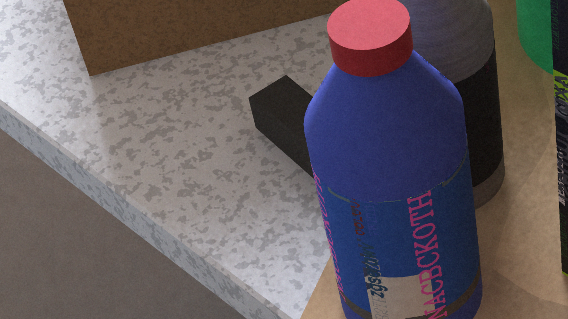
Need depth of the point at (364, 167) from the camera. Its depth is about 529 mm.
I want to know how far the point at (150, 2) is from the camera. It's roughly 738 mm from the lens.
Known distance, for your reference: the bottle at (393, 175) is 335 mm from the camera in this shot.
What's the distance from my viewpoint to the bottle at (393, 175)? According to the information above, 335 mm.
